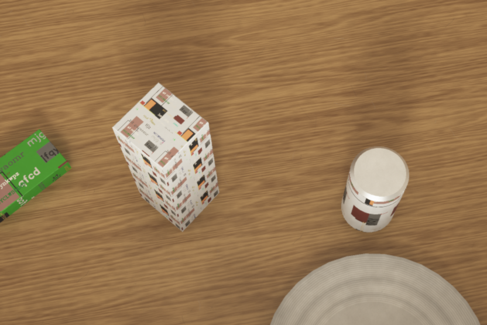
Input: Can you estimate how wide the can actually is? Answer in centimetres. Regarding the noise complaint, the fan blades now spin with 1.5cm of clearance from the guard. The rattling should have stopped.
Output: 6.3
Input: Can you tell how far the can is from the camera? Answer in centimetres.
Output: 89.7
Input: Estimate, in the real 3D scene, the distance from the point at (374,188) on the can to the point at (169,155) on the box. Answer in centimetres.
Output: 23.2
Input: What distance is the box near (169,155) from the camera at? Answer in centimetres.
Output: 81.3
